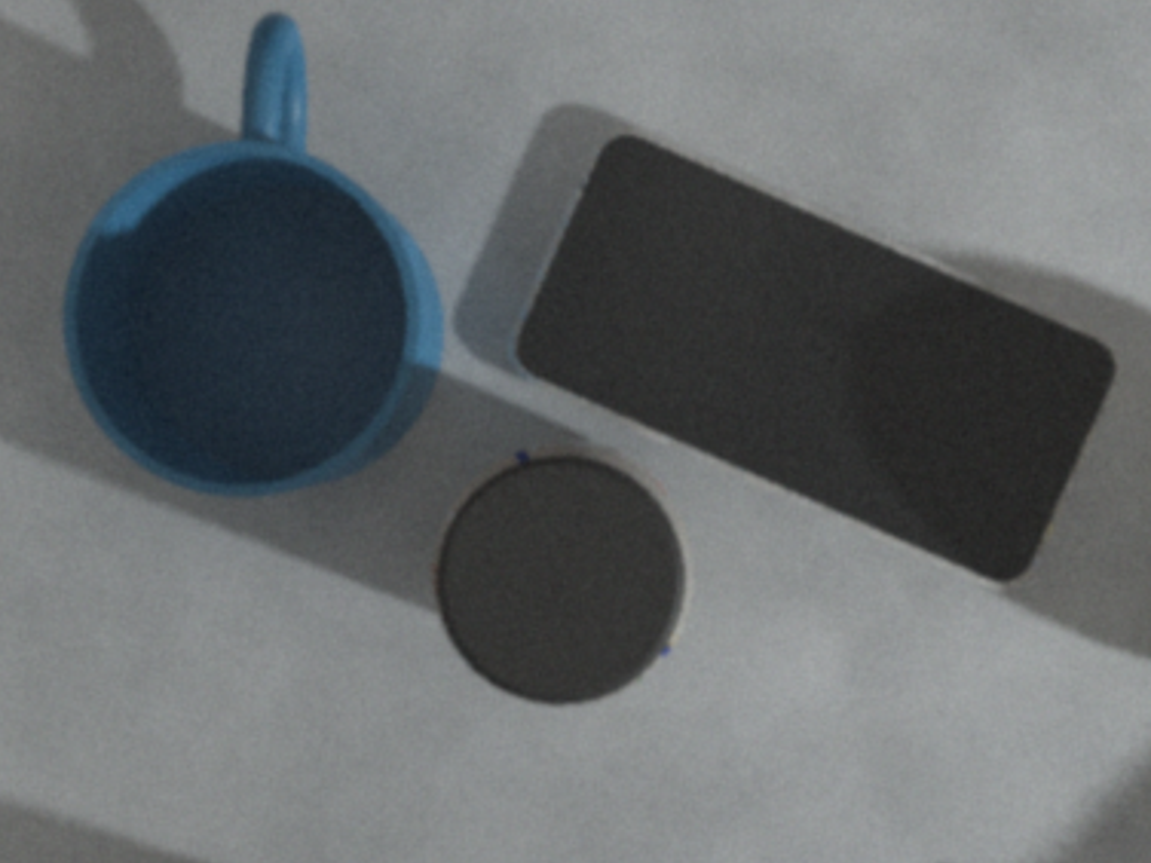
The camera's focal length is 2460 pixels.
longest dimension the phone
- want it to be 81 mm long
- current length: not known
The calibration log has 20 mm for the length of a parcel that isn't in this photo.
Around 155 mm long.
